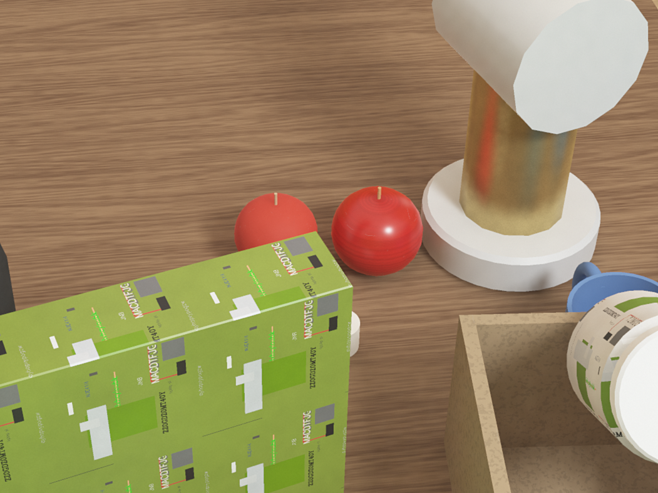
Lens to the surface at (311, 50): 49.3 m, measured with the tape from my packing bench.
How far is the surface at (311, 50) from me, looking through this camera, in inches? About 49.3 inches, going by the photo. Is 49.3 m a typo?
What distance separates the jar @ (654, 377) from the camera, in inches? Roughly 27 inches.
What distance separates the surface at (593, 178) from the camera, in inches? Roughly 43.6 inches.
